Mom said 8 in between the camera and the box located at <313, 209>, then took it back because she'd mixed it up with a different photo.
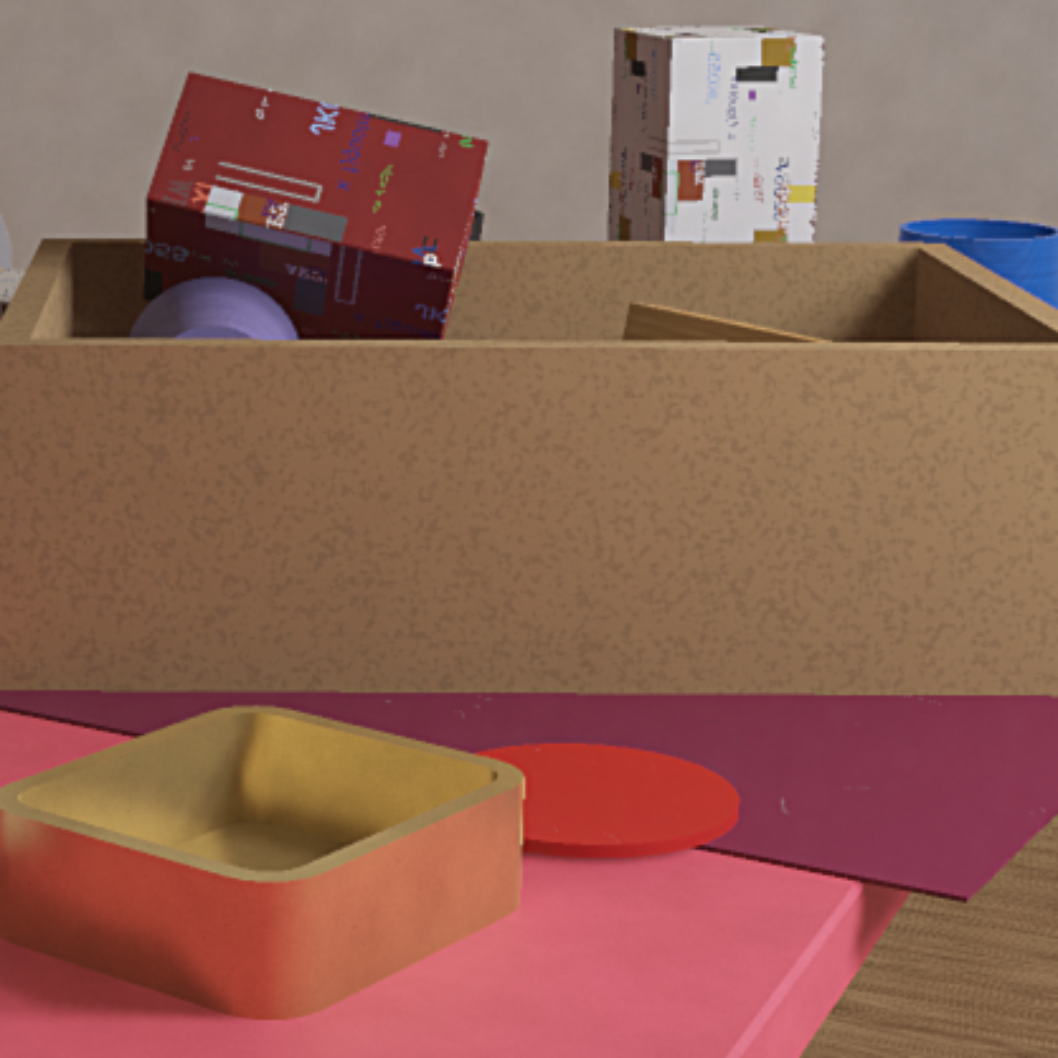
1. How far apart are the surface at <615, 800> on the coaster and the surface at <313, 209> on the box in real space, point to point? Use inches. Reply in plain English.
In the real scene, the surface at <615, 800> on the coaster and the surface at <313, 209> on the box are separated by 13.2 in, point to point.
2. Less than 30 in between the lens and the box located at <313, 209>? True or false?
false
